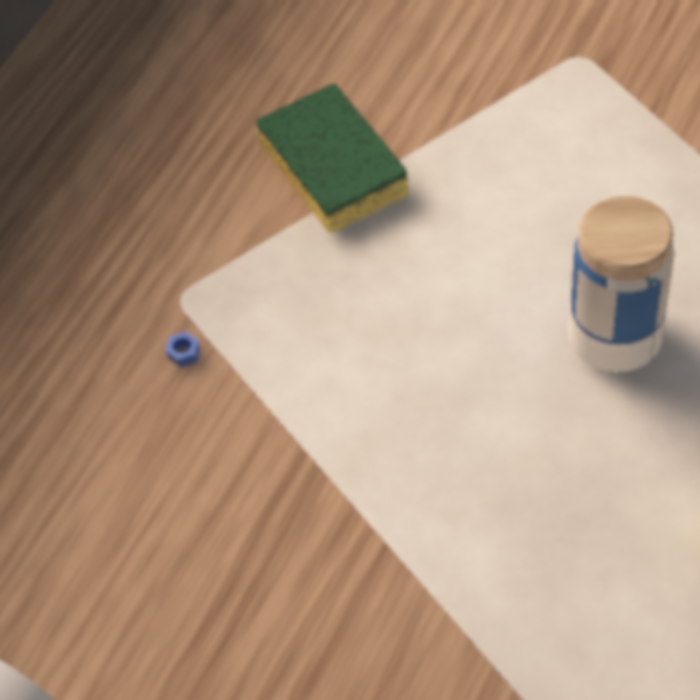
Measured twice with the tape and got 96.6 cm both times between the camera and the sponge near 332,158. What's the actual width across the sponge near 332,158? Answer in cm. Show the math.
Depth ≈ 96.6 cm, as given
Opposite edges: (293, 187), (369, 128)
Span in the image = √((369 - 293)² + (187 - 128)²) = 96 px
Focal length ≈ 1580 px
True span = depth × span in the image / focal length = 96.6 × 96 / 1580 = 5.9 cm
